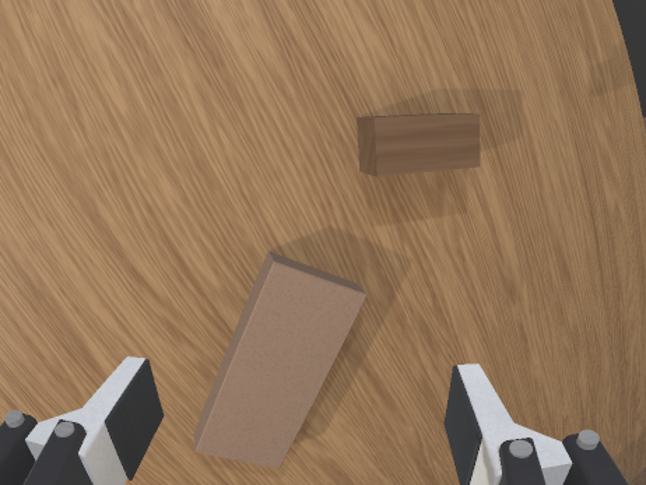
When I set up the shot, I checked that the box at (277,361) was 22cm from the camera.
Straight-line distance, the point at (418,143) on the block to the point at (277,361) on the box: 13cm.
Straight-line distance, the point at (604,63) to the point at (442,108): 14.9cm.
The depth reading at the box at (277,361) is 22cm.
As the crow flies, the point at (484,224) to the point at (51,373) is 26.9cm.
